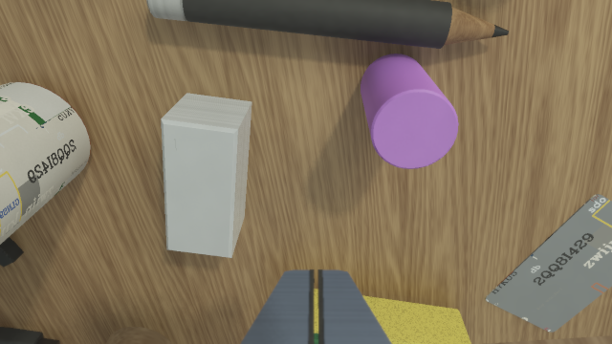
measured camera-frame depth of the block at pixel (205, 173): 17 cm
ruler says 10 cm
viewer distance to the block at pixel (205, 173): 10 cm
